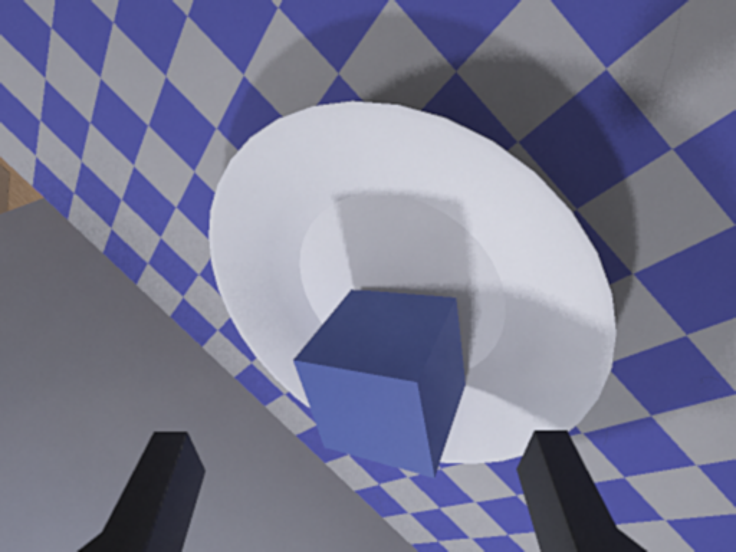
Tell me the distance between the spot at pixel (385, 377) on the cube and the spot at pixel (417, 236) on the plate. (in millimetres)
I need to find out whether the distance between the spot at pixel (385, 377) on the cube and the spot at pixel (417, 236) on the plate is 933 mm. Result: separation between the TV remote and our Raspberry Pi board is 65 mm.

64 mm

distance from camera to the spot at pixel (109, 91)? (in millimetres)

220 mm

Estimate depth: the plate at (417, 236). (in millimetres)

183 mm

